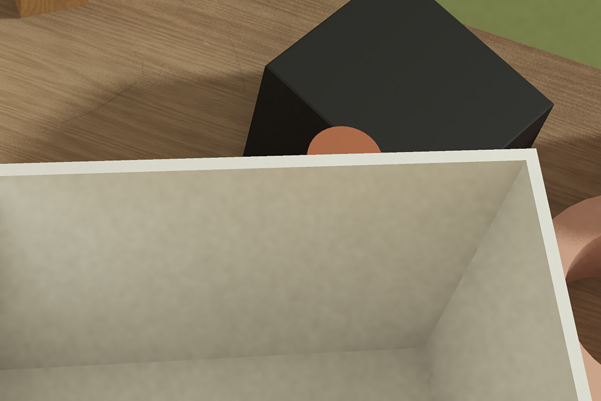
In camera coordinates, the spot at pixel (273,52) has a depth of 0.805 m.
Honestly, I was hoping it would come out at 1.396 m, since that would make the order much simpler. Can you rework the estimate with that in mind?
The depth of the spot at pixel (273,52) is 0.805 m.
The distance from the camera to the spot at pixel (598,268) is 0.764 m.
